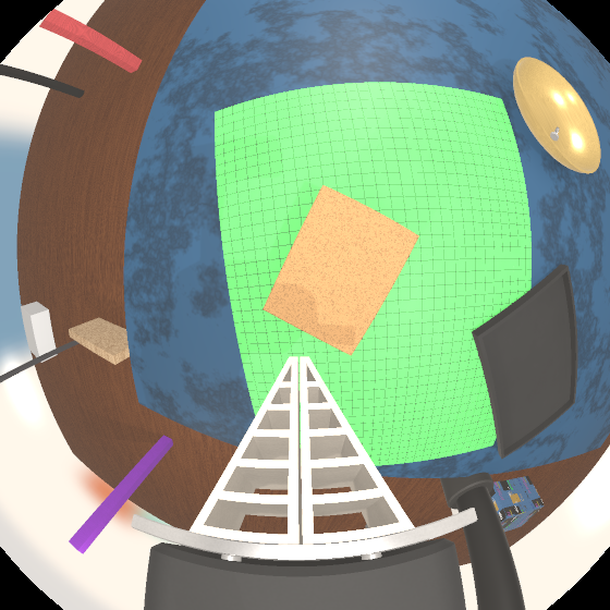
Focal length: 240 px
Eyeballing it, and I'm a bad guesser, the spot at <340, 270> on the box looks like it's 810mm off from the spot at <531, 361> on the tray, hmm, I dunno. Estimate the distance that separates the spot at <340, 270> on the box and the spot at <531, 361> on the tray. around 279mm
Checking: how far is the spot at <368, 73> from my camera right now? around 167mm
